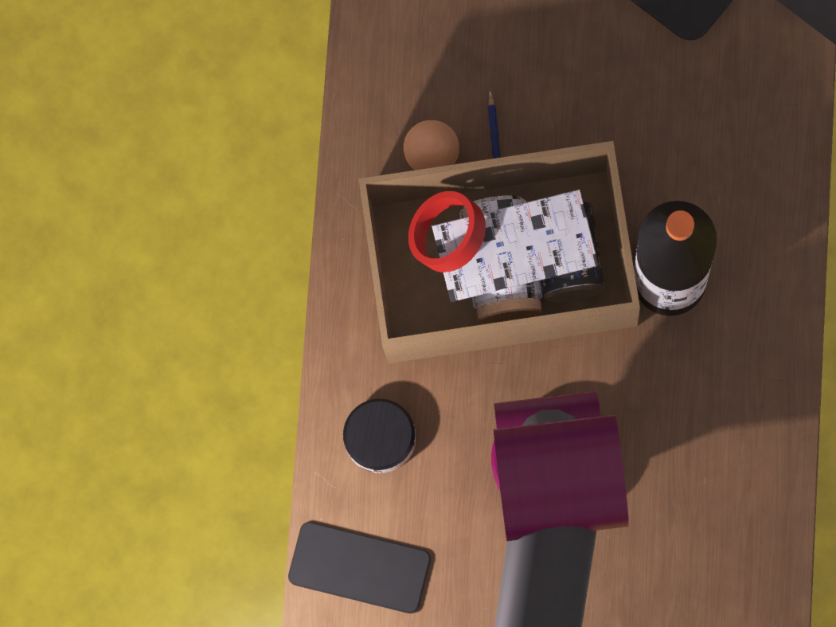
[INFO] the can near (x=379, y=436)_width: 0.09 metres
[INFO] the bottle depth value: 3.08 metres
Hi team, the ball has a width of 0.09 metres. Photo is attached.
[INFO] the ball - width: 0.09 metres
